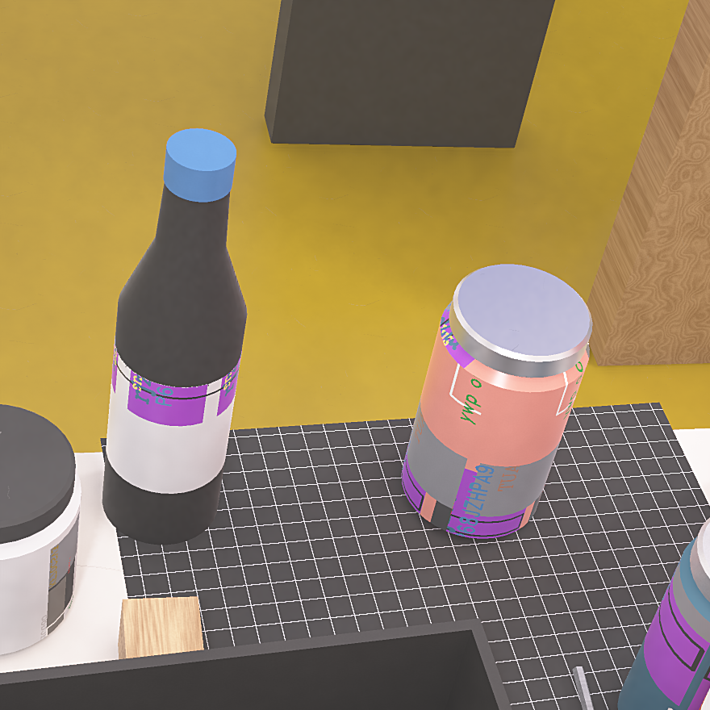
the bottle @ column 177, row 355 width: 5.9 cm
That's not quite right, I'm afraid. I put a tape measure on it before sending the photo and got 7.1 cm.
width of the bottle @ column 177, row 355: 7.1 cm
